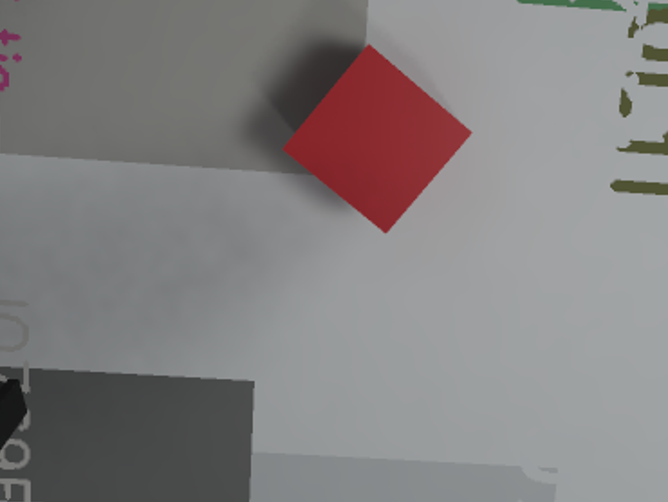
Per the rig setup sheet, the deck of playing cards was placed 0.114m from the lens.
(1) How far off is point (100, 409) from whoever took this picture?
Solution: Around 0.267m.
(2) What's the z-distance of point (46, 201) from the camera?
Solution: Around 0.252m.
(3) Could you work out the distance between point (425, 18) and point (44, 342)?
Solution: Around 0.155m.
